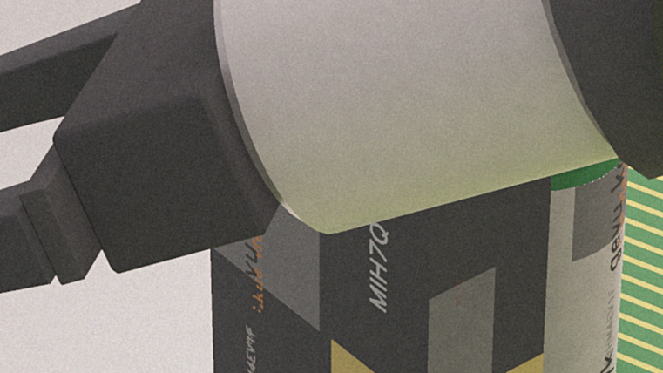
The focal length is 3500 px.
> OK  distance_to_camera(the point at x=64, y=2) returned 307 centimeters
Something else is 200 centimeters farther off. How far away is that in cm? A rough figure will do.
507 centimeters
